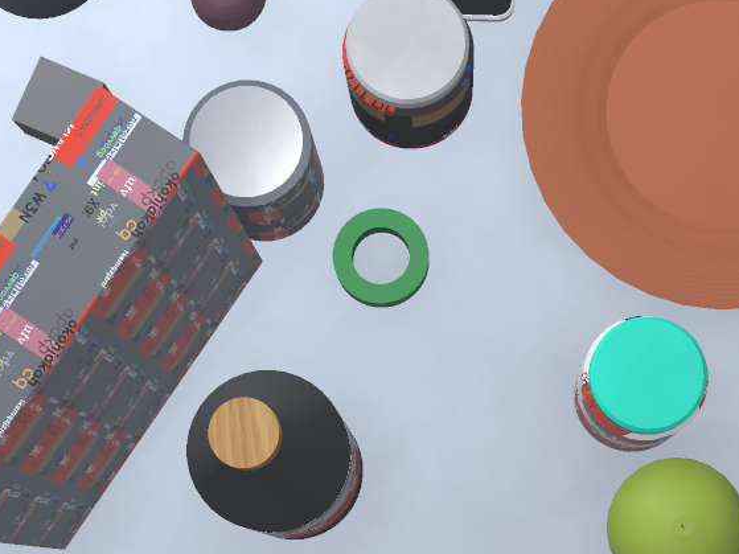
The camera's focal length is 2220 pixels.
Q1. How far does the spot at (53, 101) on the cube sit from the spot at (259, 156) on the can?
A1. around 15.5 centimetres

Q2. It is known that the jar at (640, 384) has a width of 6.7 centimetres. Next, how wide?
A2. 6.7 centimetres

